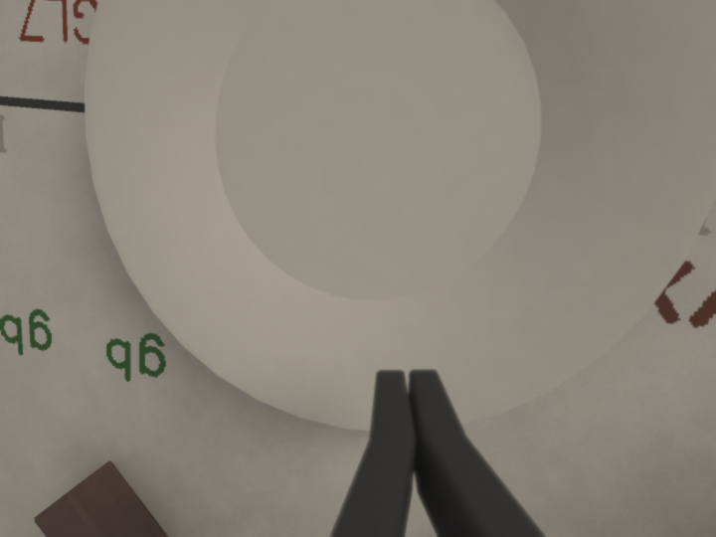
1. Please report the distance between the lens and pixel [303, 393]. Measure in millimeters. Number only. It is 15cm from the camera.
150
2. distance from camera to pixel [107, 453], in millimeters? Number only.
201
